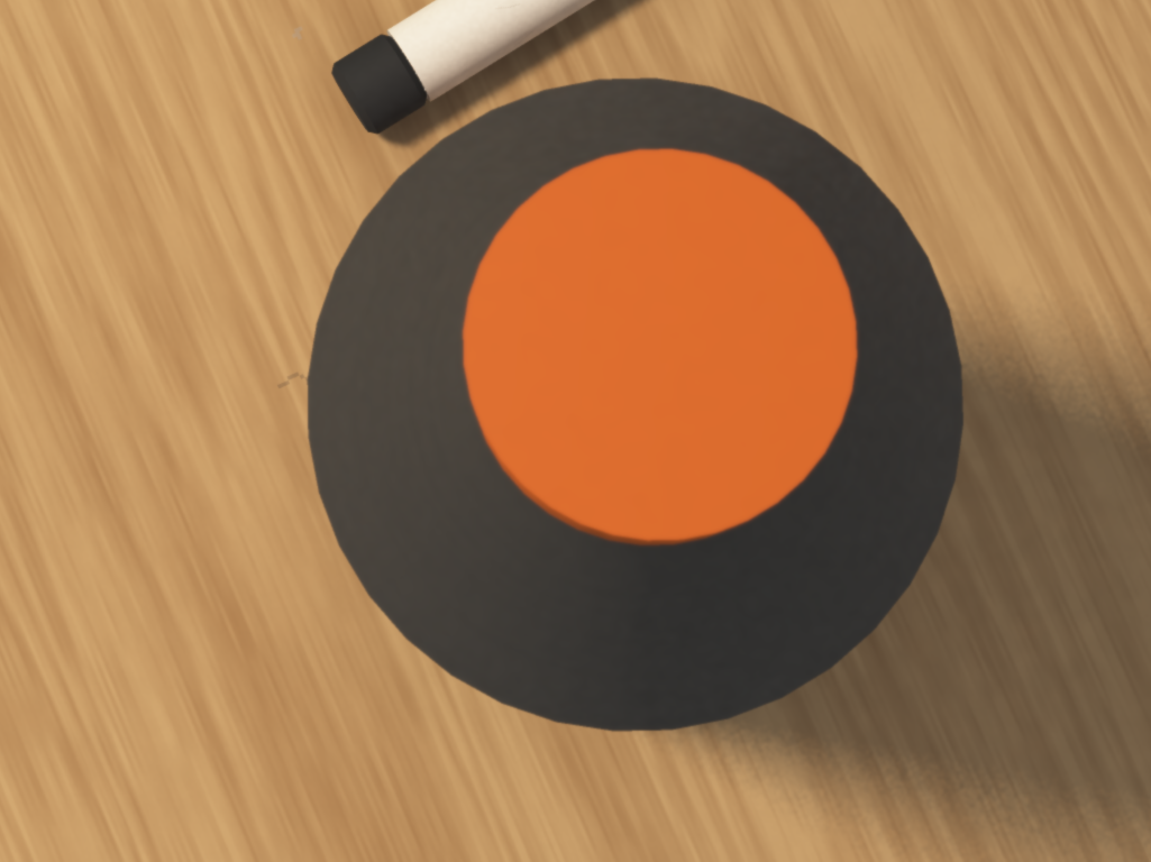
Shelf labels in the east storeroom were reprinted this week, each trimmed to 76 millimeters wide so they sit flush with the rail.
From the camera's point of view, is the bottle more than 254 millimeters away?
nope
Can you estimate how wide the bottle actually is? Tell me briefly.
Something like 63 millimeters.
